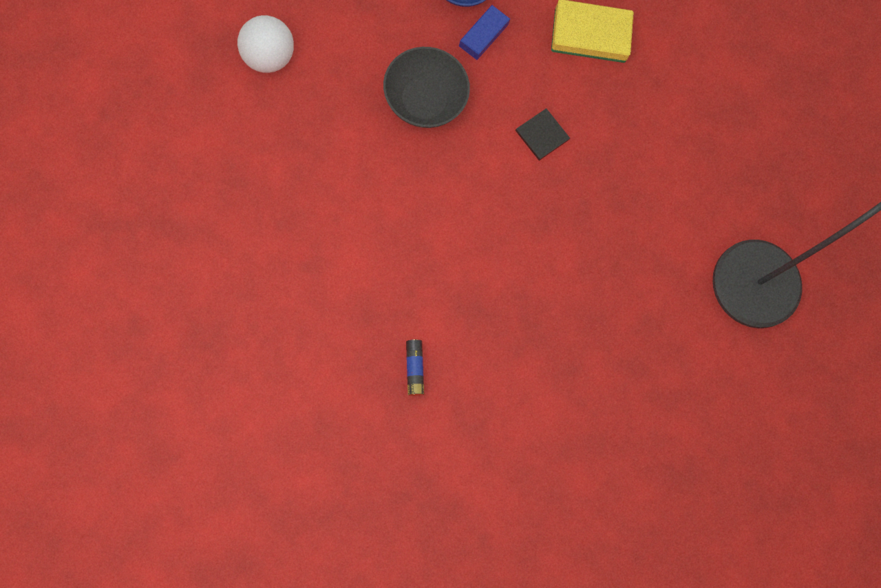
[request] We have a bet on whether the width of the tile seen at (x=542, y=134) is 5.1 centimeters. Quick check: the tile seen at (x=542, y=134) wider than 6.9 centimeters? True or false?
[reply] False
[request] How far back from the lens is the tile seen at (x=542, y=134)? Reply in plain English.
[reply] 129.4 centimeters, roughly.
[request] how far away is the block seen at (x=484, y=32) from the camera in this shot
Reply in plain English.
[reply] It's roughly 130.6 centimeters from the lens.
